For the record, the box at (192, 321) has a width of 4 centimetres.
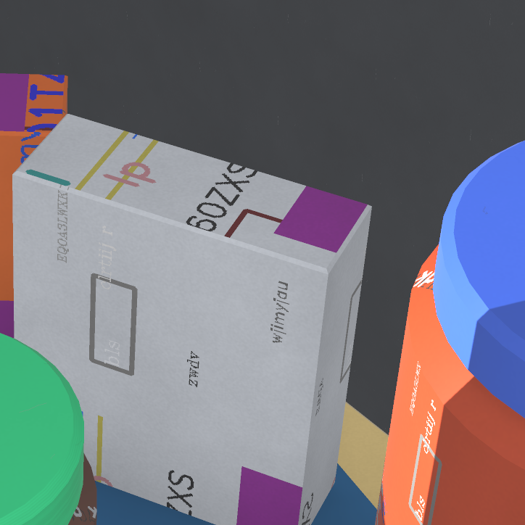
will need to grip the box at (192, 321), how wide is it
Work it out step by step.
Actual size = 4.0 cm (as stated)
So the width is 4.0 cm.
